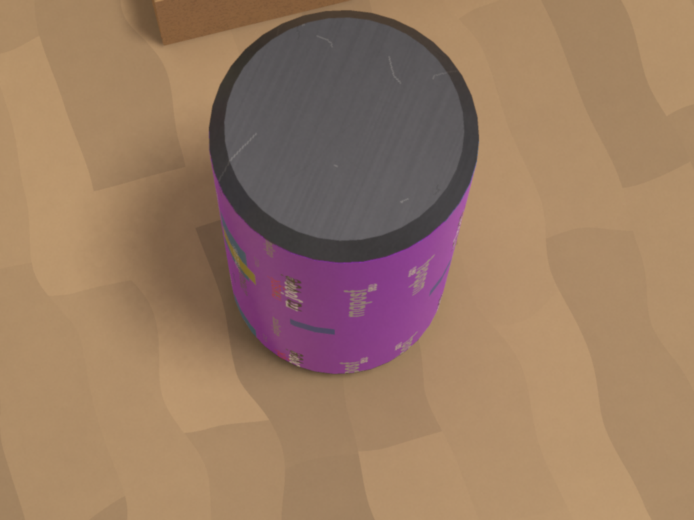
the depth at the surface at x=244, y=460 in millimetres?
That's 504 millimeters.
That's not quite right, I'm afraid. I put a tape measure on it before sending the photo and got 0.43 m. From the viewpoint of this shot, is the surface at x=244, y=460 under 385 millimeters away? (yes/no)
No.
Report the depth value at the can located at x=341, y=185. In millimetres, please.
The depth is 342 millimeters.
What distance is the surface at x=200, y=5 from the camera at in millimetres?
Depth: 447 millimeters.
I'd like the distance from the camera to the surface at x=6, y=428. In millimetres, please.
That's 431 millimeters.
